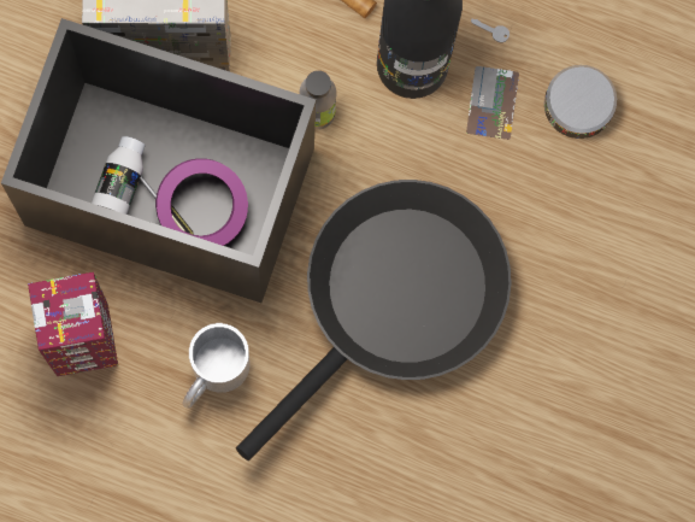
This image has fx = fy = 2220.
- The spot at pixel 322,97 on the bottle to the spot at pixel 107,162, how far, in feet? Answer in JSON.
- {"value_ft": 0.9}
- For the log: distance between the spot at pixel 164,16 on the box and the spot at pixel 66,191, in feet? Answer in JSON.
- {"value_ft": 1}
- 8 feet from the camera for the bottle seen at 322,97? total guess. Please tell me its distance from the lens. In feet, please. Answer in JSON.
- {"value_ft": 8.4}
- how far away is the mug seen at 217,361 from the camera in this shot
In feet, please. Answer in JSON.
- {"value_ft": 8.6}
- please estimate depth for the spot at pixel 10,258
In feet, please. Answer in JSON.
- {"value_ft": 8.7}
